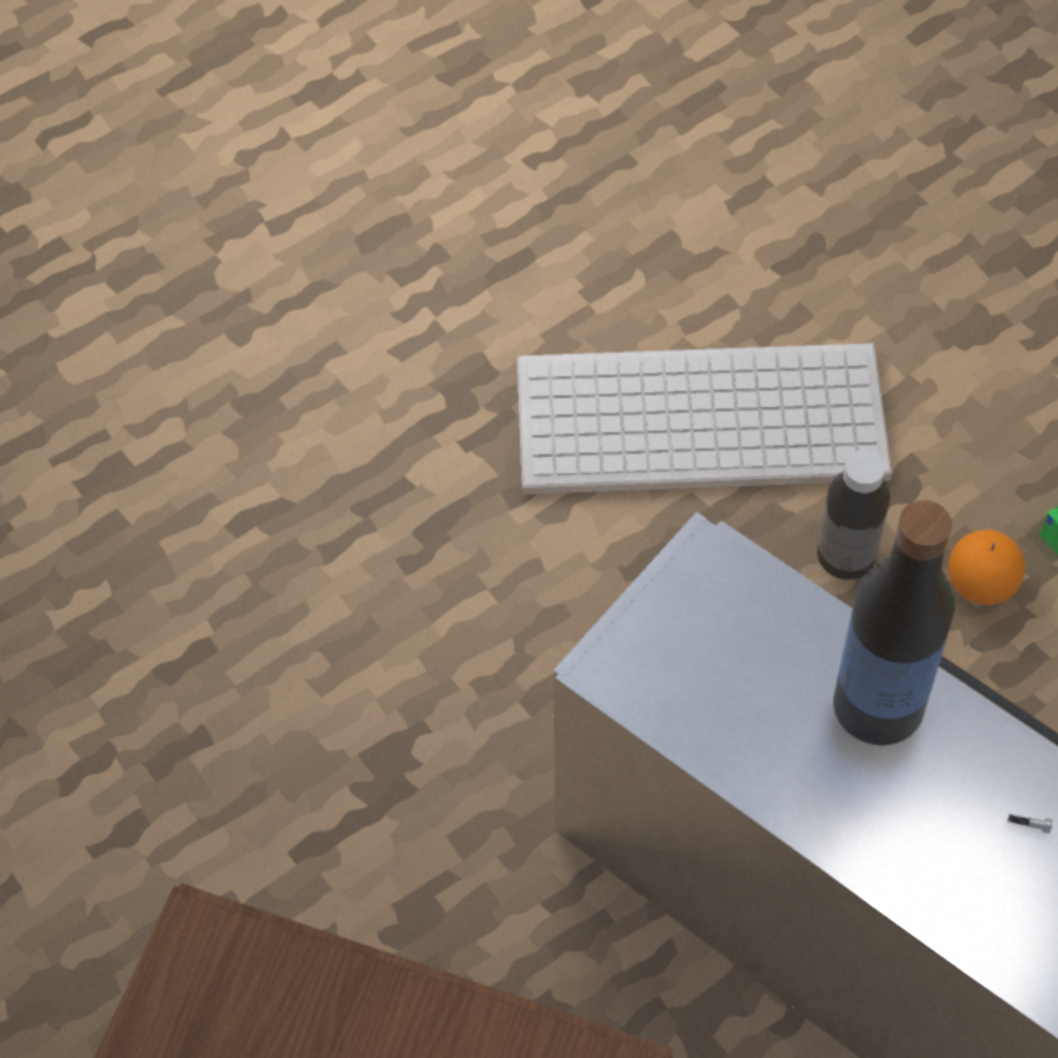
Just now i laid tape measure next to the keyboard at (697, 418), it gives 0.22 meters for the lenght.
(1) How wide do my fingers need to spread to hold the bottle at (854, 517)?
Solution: Approx. 0.03 meters
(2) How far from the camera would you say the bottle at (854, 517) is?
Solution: Approx. 1.32 meters
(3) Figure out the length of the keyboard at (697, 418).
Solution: 0.22 meters
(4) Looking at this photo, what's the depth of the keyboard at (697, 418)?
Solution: Approx. 1.42 meters
